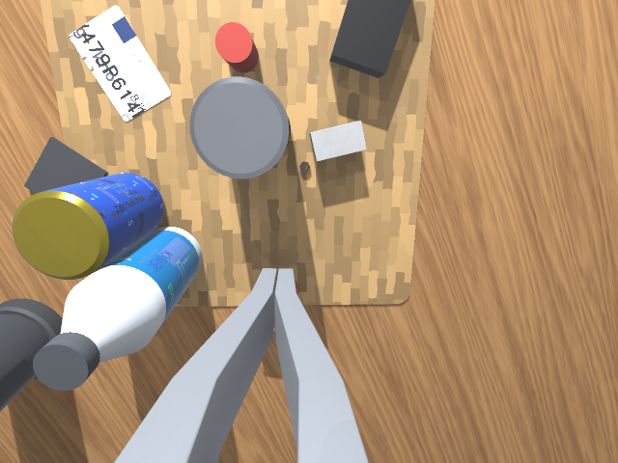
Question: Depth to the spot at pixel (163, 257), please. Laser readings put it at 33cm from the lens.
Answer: 33cm.

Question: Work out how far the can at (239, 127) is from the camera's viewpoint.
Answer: 25.6cm.

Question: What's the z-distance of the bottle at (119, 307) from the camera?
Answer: 25.5cm.

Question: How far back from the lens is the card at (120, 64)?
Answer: 36cm.

